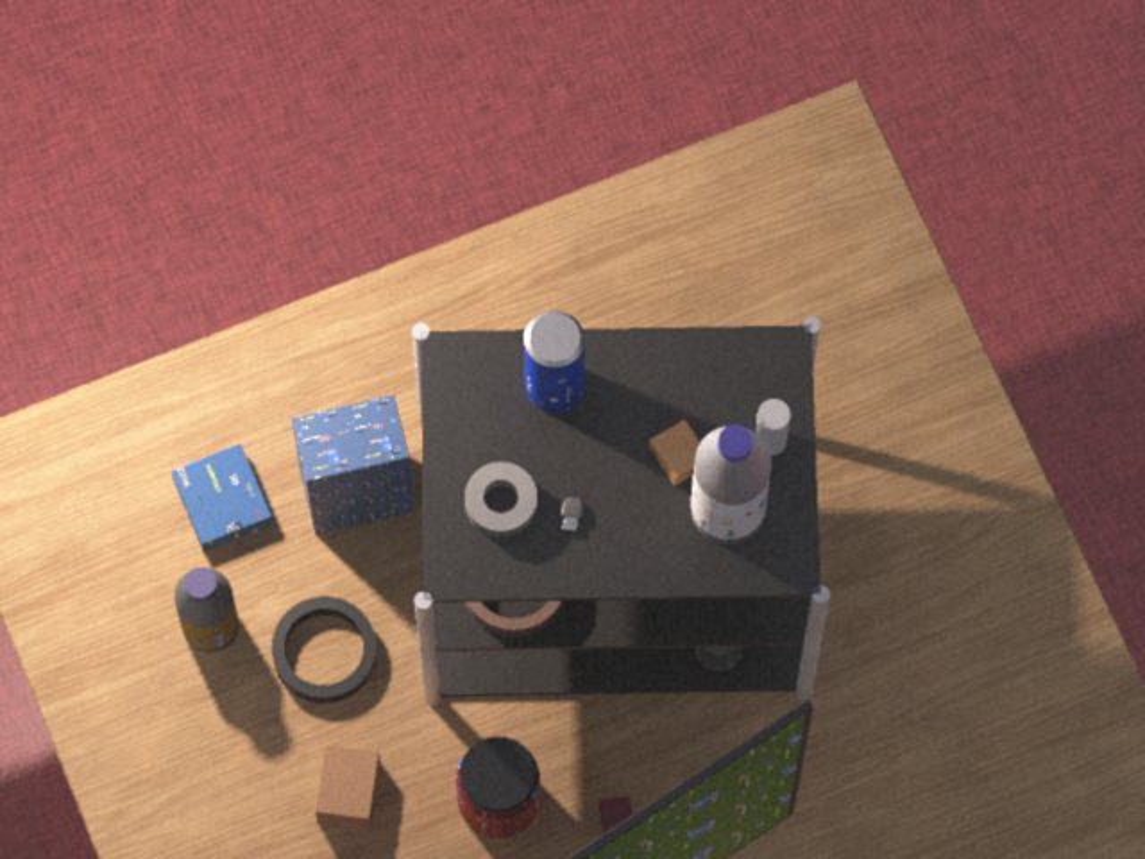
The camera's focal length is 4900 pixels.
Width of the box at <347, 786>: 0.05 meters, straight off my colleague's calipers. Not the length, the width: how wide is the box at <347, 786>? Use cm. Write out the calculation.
True size ≈ 5.0 cm (as stated)
No estimate is needed, so the answer is 5.0 cm.
